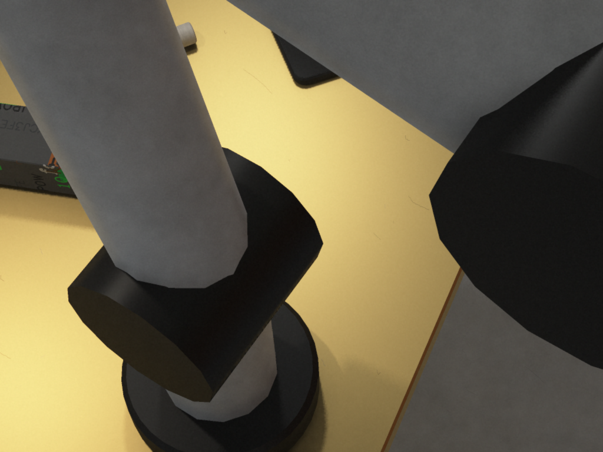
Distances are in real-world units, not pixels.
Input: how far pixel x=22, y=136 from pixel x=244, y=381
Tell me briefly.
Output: Roughly 29.3 cm.
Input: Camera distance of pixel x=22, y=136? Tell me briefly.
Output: About 97.1 cm.
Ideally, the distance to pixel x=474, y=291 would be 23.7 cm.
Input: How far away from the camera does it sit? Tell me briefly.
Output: I'd say 179 cm.
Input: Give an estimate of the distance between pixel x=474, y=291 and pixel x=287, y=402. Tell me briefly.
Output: About 96.4 cm apart.
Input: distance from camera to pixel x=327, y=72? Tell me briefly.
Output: About 103 cm.
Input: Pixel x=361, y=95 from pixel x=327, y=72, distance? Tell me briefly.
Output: My estimate is 3.4 cm.
